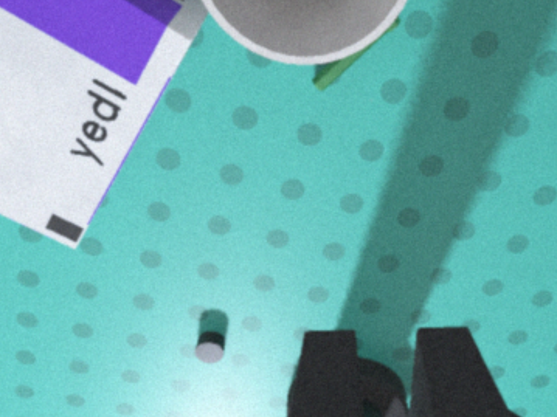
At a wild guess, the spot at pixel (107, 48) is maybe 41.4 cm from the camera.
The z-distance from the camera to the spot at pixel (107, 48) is 24.2 cm.
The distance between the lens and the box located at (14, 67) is 24.9 cm.
